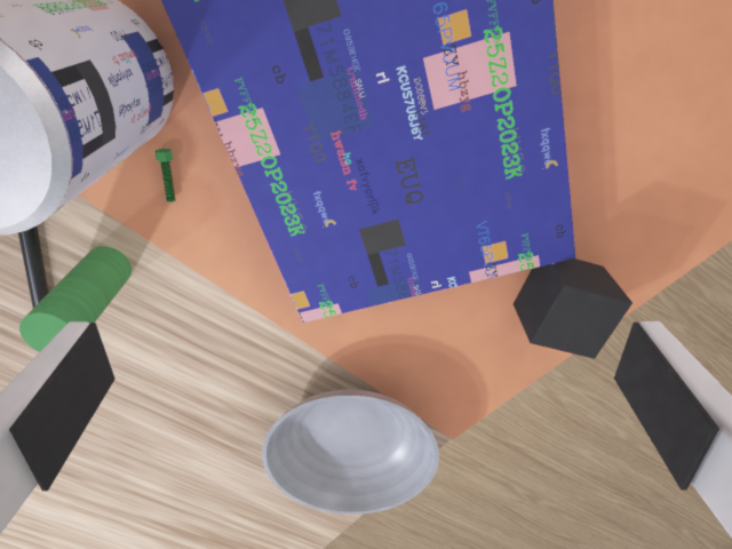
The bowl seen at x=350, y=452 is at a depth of 38.8 cm.
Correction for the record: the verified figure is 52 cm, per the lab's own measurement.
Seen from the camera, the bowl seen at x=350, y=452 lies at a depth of 52 cm.
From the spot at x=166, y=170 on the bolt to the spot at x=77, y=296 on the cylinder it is 10.7 cm.
